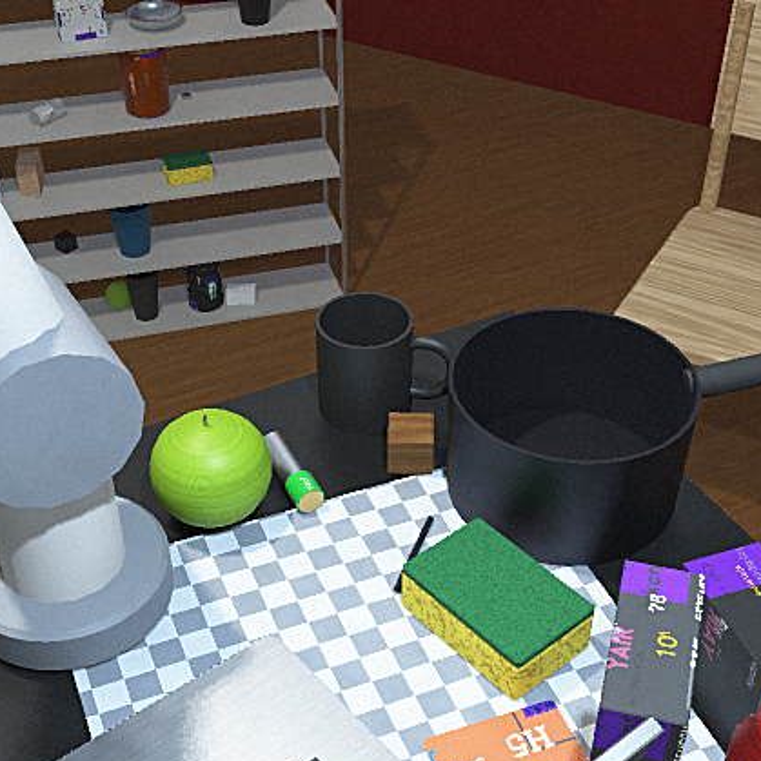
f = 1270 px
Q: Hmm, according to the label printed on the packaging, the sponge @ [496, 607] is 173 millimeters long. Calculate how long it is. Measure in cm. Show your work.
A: Physical span ≈ 17.3 cm (given)
So the length is 17.3 cm.
